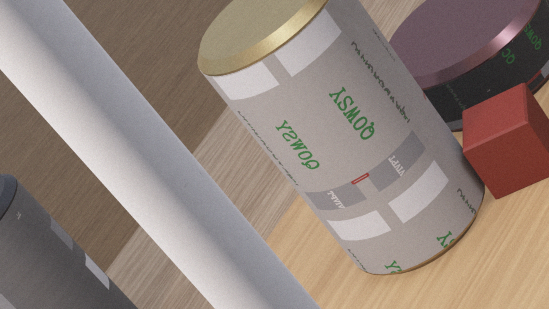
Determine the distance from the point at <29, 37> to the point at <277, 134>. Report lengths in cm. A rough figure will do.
26
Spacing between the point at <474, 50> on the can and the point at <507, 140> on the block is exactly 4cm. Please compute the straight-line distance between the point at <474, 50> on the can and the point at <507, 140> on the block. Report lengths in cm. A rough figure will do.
4
